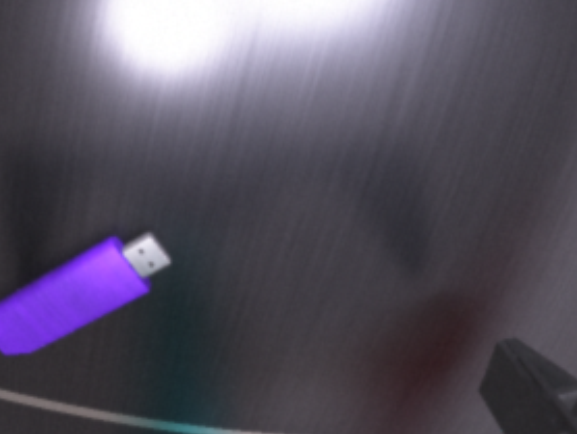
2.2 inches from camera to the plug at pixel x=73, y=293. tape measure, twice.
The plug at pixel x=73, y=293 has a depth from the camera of 2.2 inches.
